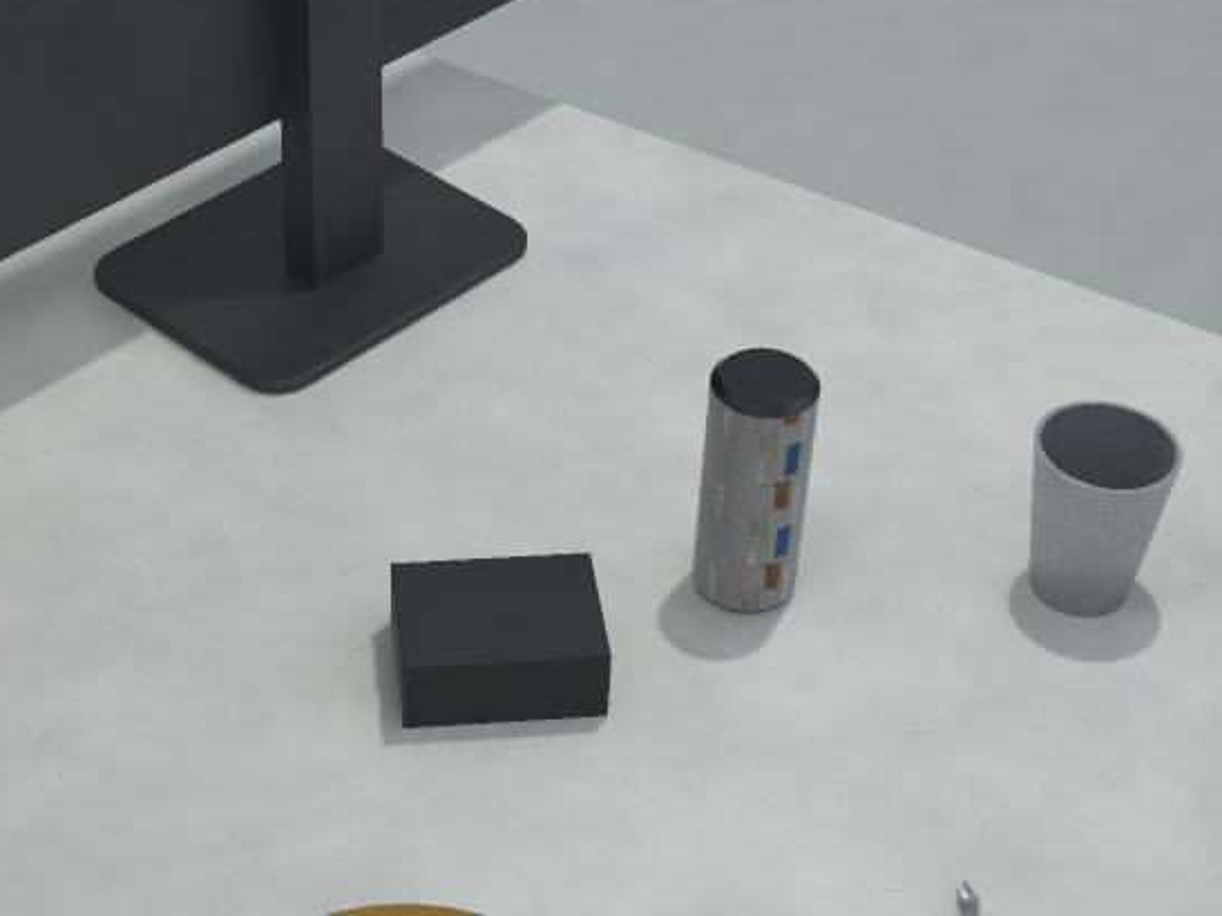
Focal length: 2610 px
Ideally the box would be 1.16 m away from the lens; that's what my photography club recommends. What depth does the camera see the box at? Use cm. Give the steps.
Physical span ≈ 10.1 cm
Edge pixels: (395, 646), (607, 633)
Span in pixels = √((607 - 395)² + (646 - 633)²) = 212 px
Depth = focal length · physical span / span in pixels = 2610 · 10.1 / 212 = 124.3 cm
